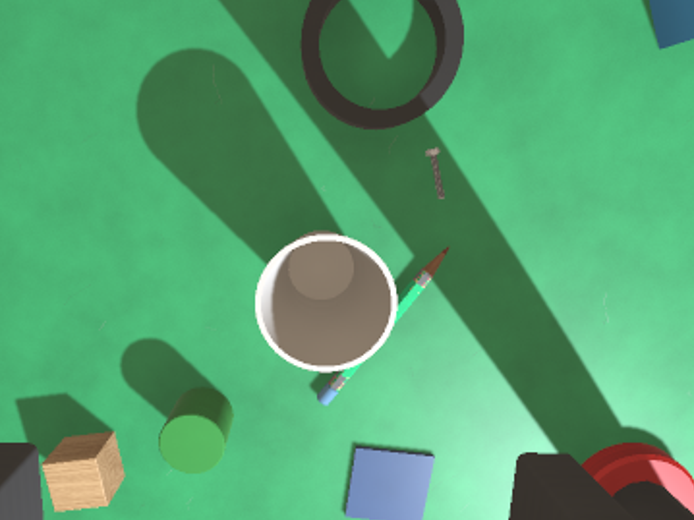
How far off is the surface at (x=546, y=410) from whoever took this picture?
Close to 41.4cm.

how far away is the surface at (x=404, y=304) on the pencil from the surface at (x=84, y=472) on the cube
Roughly 25.5cm.

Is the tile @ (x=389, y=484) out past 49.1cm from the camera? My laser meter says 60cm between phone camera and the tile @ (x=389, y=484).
yes

